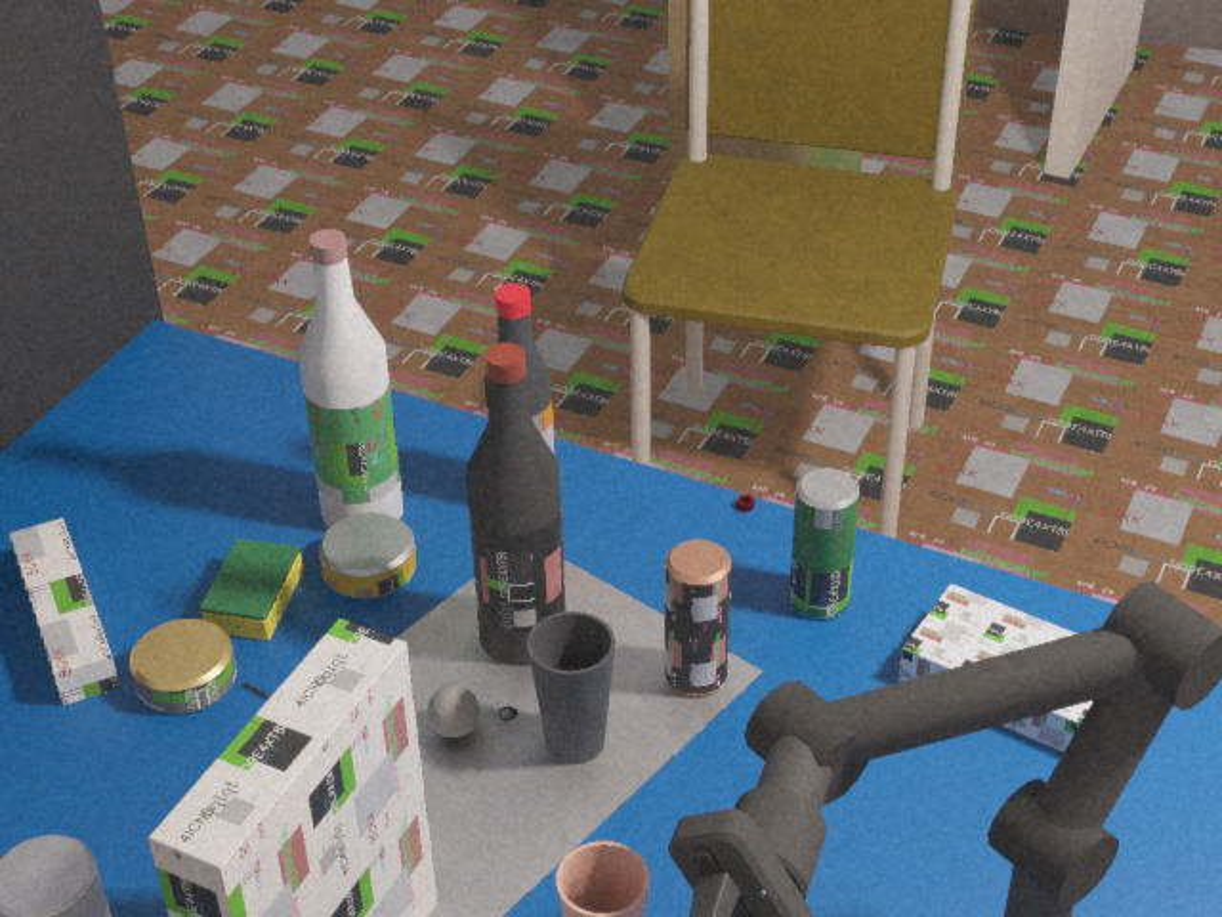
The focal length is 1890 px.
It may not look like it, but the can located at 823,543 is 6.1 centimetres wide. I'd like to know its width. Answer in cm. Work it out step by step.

Actual span = 6.1 cm (given)
So the width is 6.1 cm.
